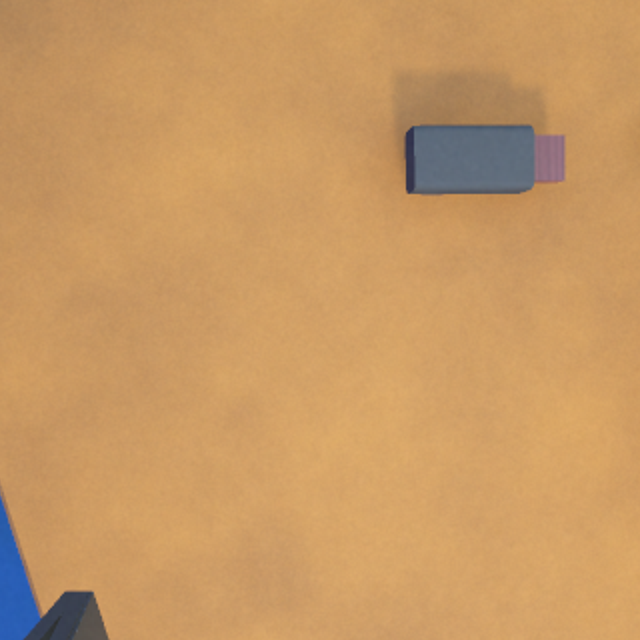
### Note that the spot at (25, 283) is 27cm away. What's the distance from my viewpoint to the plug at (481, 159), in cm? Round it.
Around 26cm.

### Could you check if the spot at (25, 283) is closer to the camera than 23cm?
Nope.

